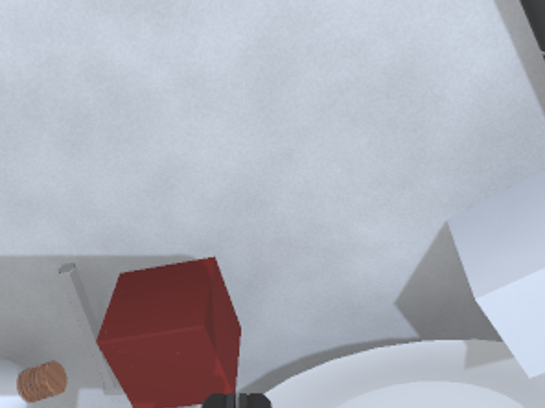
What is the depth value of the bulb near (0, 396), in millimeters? 206 mm
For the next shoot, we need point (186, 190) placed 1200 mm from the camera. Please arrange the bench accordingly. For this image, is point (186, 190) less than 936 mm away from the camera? Yes
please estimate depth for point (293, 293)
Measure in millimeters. 205 mm
